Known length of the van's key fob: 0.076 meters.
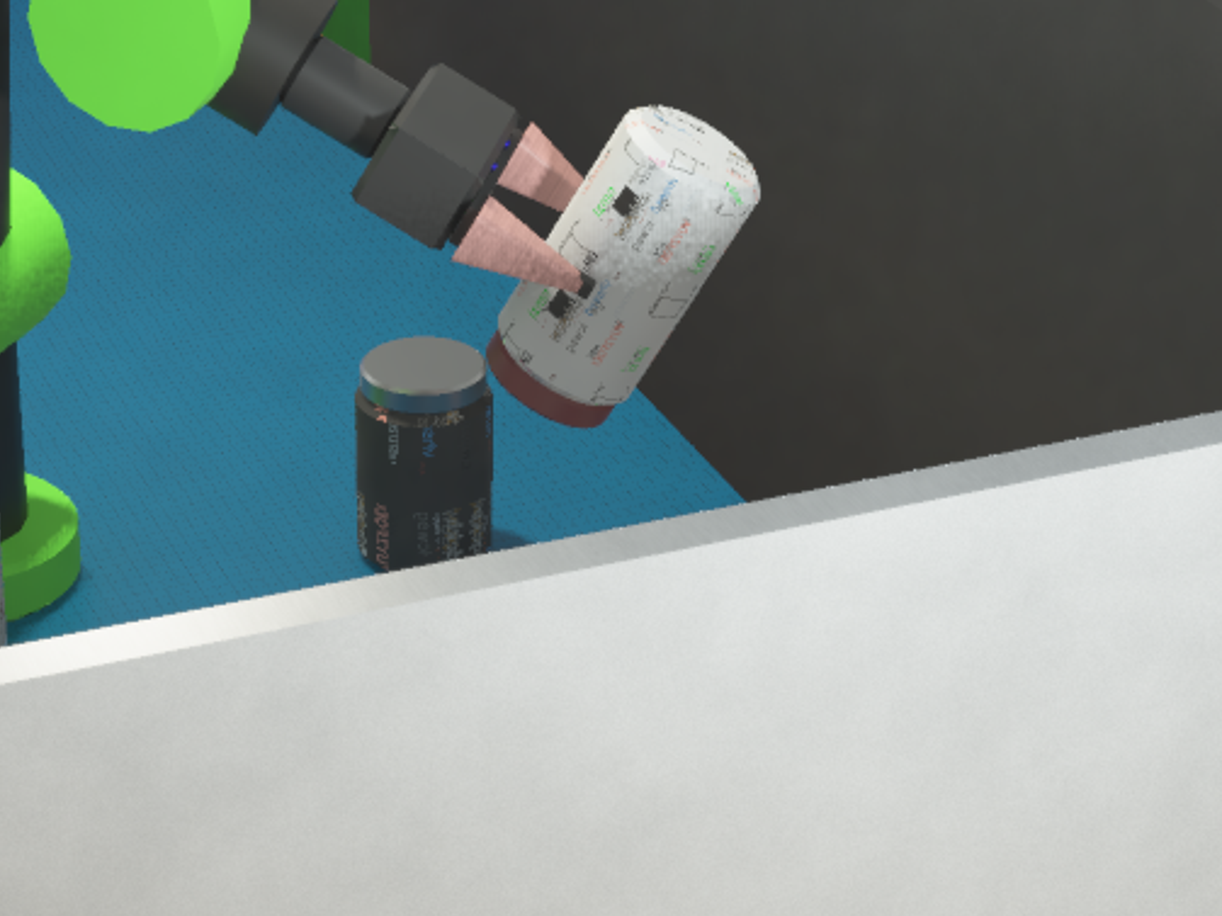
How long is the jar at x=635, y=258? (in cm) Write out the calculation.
Distance from the camera ≈ 185.8 cm
Edge pixels: (527, 407), (710, 129)
Span in pixels = √((710 - 527)² + (407 - 129)²) = 333 px
Focal length ≈ 3800 px
Physical span = distance from the camera × span in pixels / focal length = 185.8 × 333 / 3800 = 16.3 cm
